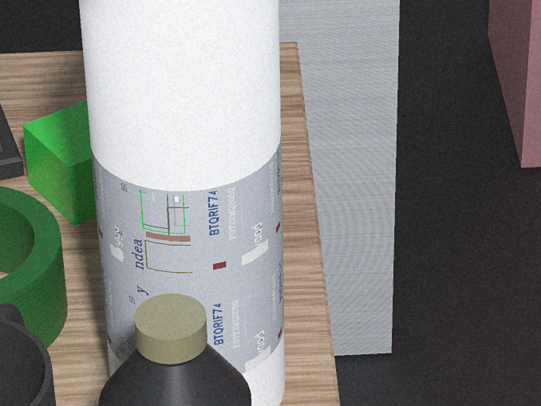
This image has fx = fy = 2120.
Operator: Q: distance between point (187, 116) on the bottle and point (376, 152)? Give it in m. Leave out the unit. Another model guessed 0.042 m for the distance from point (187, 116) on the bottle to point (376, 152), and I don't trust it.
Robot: 1.35
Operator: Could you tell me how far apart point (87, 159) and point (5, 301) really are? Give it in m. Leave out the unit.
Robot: 0.13
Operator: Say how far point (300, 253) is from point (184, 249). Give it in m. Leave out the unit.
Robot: 0.201
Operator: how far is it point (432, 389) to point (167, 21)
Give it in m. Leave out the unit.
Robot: 1.536
